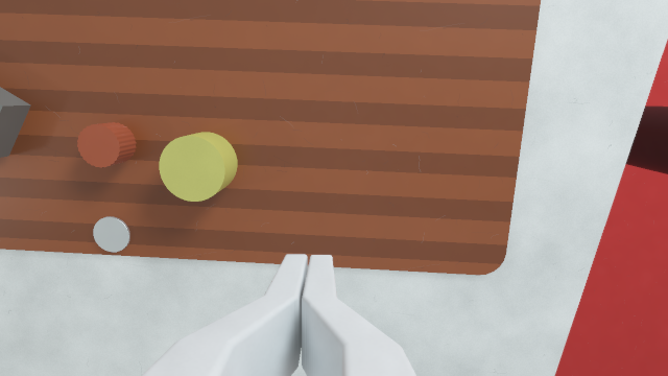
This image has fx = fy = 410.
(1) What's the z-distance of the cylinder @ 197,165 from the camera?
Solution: 23.8 centimeters, roughly.
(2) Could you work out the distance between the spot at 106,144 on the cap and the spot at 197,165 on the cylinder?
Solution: I get 5.9 centimeters.
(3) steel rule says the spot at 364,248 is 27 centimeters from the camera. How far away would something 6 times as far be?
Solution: That comes to 162 centimeters.
